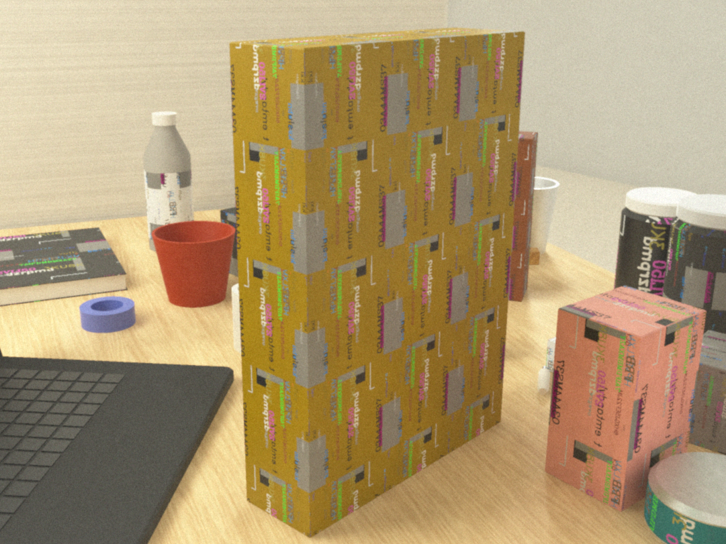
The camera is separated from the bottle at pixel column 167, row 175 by 1.098 m.
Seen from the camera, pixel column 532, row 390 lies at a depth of 0.766 m.
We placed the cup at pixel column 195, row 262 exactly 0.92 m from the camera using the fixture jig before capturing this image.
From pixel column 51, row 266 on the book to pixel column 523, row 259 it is 0.529 m.
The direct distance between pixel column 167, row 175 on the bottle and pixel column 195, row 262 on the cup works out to 0.218 m.
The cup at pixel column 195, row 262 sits 0.92 m from the camera.
